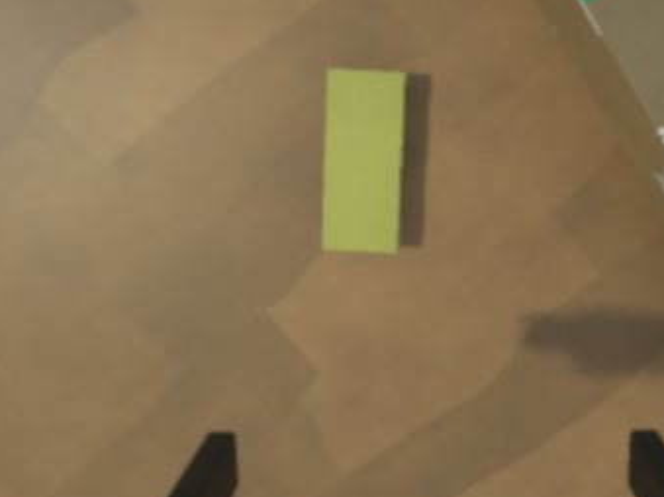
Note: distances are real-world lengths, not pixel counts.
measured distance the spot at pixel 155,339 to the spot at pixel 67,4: 0.123m
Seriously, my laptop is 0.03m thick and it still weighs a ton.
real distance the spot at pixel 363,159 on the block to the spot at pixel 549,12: 0.08m
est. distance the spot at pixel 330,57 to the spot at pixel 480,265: 0.092m
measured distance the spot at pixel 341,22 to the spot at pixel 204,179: 0.075m
